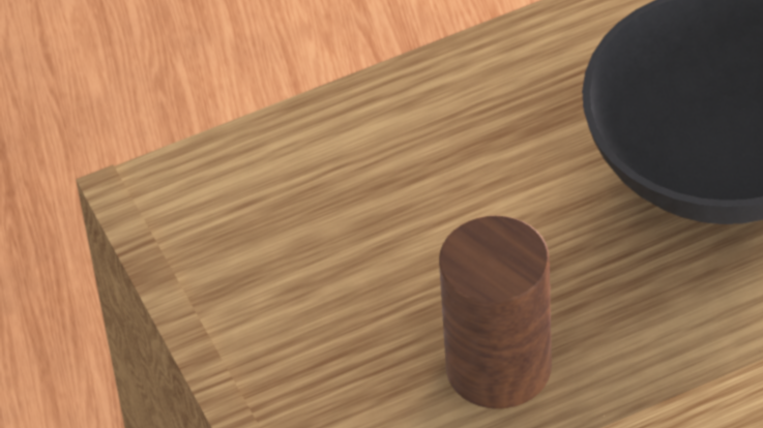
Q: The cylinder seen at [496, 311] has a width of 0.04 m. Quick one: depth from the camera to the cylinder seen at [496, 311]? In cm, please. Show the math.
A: Physical size ≈ 4.0 cm (your figure)
Opposite edges: (442, 313), (550, 310)
Size in pixels = sqrt((550 - 442)^2 + (313 - 310)^2) = 108 px
Focal length ≈ 3490 px
Depth = focal length * physical size / size in pixels = 3490 * 4.0 / 108 = 129.3 cm
